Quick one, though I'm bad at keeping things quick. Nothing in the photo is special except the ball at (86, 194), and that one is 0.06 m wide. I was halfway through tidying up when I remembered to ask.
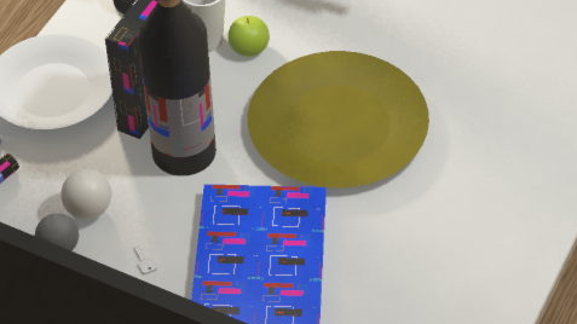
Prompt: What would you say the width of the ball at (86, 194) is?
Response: 0.06 m.

